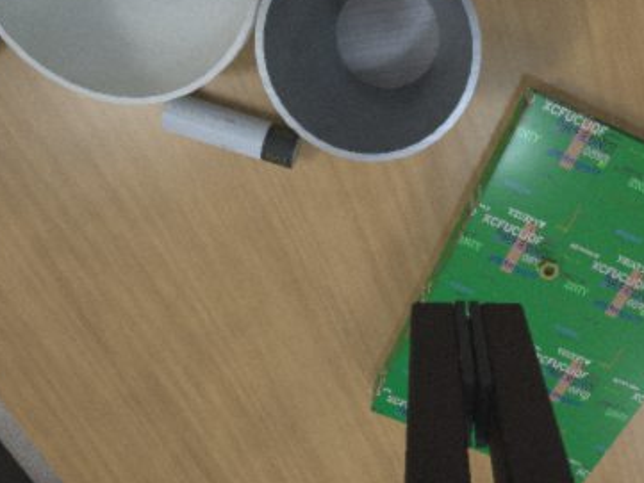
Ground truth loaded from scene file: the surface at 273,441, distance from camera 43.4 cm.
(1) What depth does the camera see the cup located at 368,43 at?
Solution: 29.3 cm
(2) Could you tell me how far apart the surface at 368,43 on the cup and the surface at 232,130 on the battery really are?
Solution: 8.9 cm
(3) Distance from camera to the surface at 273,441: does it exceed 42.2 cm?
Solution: yes
